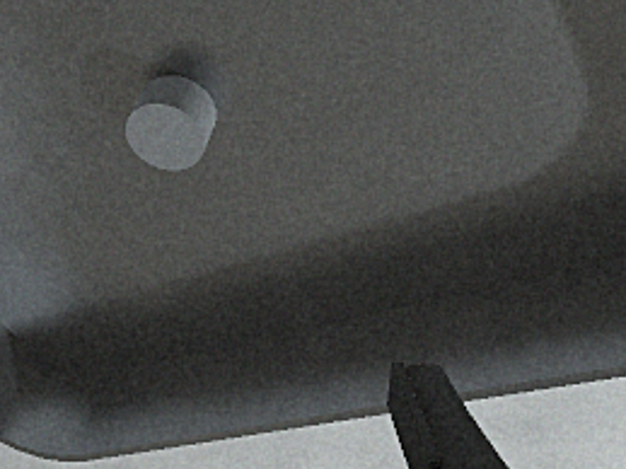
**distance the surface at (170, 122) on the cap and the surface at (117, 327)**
About 13.3 centimetres

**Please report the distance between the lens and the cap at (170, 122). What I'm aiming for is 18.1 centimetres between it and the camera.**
About 28.1 centimetres

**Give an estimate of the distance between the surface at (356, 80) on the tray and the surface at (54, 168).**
About 11.9 centimetres

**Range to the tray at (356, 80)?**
About 27.9 centimetres

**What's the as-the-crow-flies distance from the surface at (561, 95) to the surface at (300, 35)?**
About 7.7 centimetres

